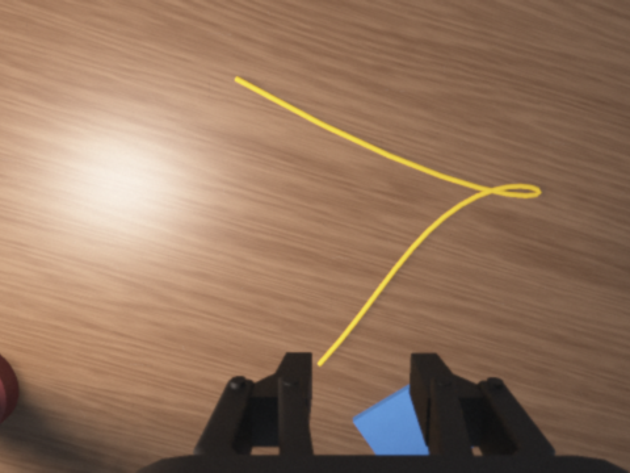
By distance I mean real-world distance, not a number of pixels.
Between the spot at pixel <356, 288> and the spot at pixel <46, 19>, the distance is 13.4 in.
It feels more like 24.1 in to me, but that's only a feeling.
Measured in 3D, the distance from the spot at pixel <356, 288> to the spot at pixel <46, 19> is 13.4 in.
